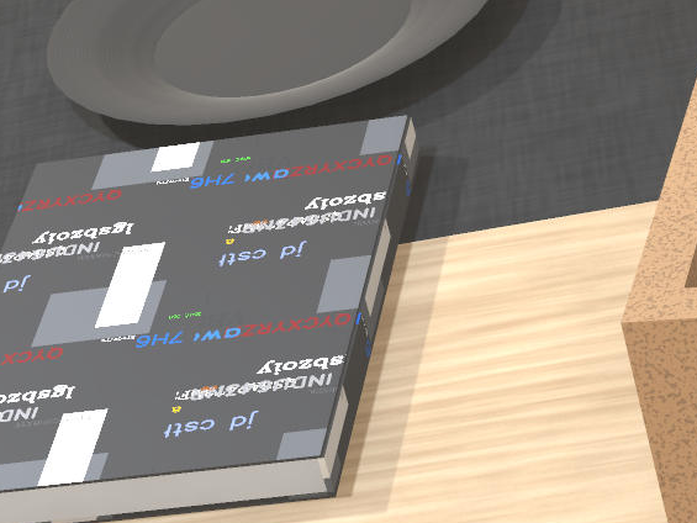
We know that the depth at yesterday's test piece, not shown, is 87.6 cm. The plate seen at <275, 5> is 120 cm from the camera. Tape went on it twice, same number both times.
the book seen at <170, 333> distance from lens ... 102.1 cm
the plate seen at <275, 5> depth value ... 120 cm
